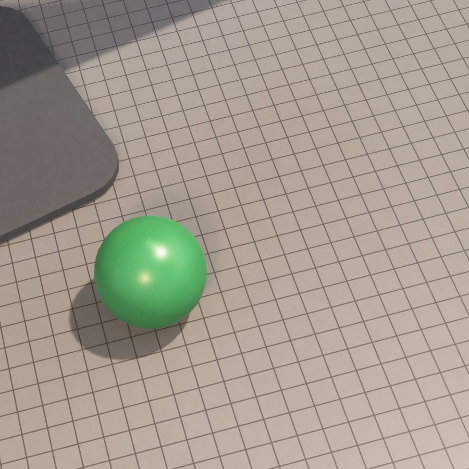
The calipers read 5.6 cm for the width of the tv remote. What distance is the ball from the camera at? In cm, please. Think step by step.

Actual span ≈ 5.5 cm
Endpoints: (94, 272), (206, 272)
Apparent span = 206 − 94 = 112 px
Focal length ≈ 1220 px
Depth = focal length × actual span / apparent span = 1220 × 5.5 / 112 = 59.9 cm
